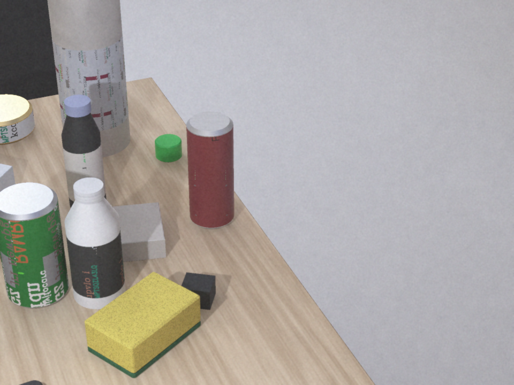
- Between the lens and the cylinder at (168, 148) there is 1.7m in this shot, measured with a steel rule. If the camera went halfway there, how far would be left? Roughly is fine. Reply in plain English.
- That comes to 0.85m.
